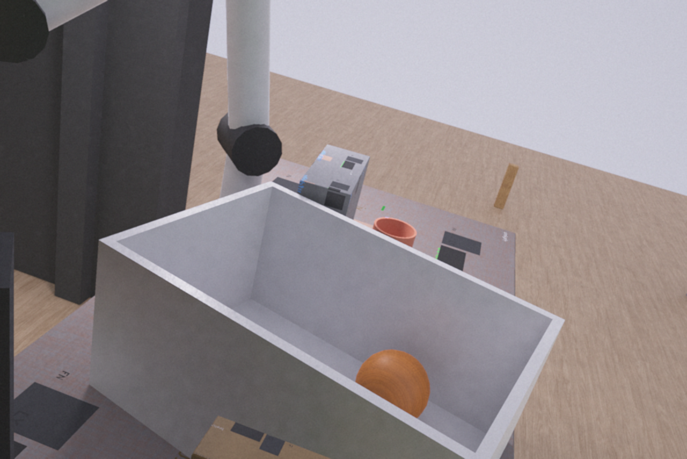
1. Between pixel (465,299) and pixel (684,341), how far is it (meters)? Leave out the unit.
2.359
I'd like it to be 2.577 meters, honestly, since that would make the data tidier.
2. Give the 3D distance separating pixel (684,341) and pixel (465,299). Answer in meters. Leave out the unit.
2.359
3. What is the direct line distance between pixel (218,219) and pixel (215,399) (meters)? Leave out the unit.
0.223
